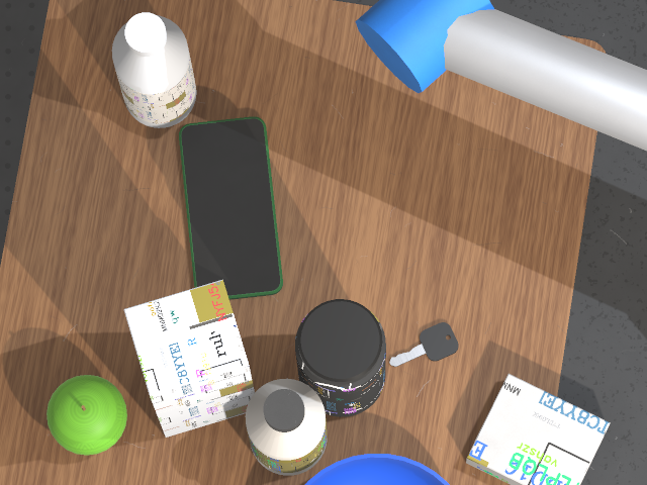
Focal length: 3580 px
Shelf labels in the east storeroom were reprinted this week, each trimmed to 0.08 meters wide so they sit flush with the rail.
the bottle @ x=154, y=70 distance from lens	2.64 meters
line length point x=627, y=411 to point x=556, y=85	0.44 meters
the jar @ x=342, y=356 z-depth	2.59 meters
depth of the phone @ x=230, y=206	2.76 meters
